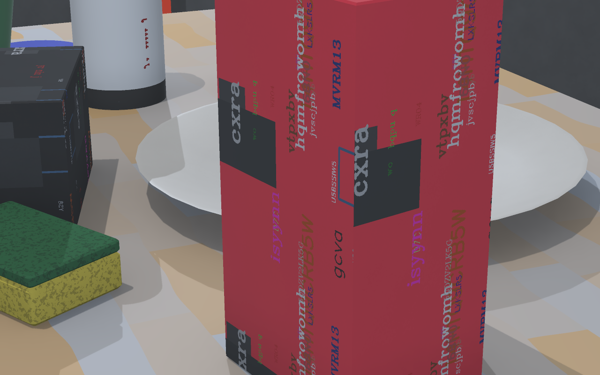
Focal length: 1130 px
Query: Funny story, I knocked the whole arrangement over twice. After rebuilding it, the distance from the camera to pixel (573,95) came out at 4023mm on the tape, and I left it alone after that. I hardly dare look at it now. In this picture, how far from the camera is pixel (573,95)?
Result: Depth: 4023mm.
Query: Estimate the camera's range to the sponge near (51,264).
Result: It's 620mm away.
